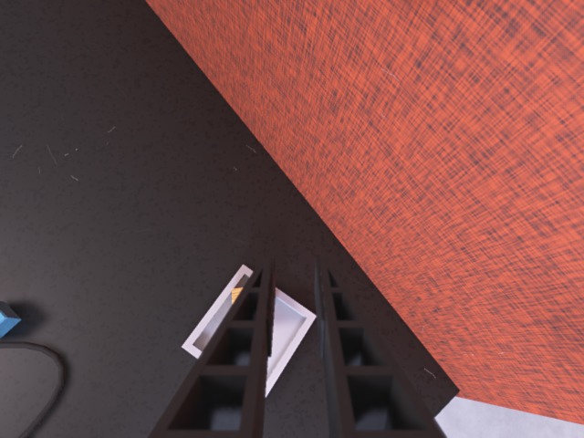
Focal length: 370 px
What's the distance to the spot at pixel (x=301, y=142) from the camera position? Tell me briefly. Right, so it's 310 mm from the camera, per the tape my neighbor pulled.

Based on your figure, 310 mm.

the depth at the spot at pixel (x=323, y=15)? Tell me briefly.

The camera is 201 mm from the spot at pixel (x=323, y=15).

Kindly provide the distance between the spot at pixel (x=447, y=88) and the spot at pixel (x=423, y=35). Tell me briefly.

25 mm

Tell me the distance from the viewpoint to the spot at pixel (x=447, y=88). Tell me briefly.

It's 163 mm away.

